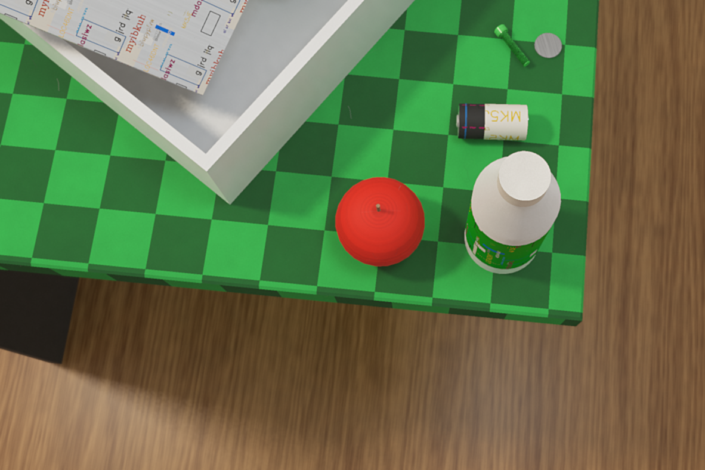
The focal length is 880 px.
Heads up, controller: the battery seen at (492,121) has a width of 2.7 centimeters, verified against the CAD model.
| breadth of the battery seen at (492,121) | 2.7 centimeters |
